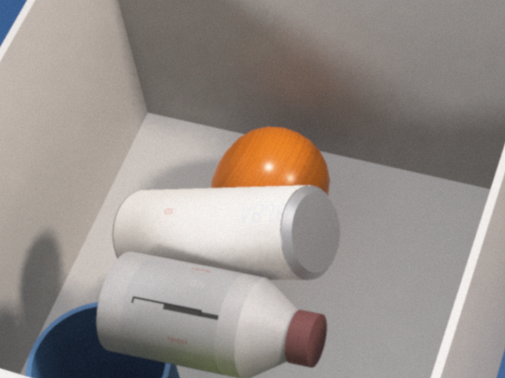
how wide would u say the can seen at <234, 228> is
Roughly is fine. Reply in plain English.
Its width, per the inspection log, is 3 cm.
3 cm
